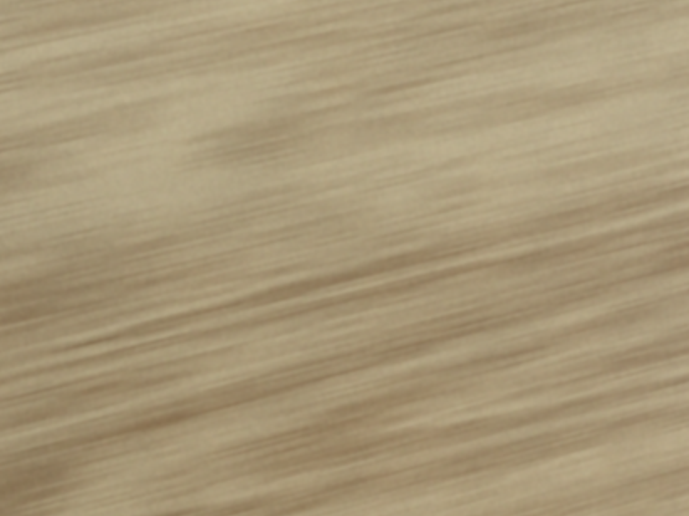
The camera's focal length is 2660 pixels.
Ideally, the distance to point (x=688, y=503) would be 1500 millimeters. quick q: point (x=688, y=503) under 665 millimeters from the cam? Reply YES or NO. NO.
